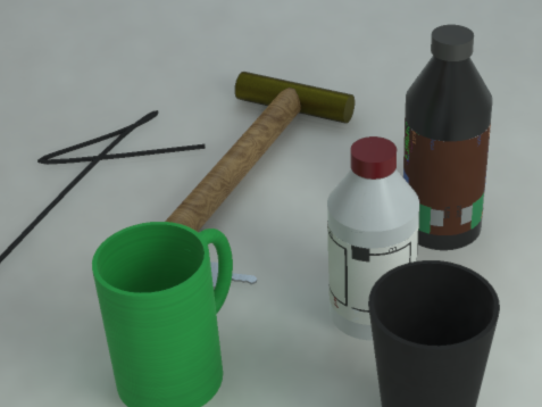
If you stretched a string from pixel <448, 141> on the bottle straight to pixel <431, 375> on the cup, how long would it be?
roughly 0.219m

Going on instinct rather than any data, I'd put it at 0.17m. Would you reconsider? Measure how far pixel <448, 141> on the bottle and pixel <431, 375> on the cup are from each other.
roughly 0.219m

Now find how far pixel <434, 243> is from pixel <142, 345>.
About 0.262m.

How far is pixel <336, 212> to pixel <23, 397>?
roughly 0.241m

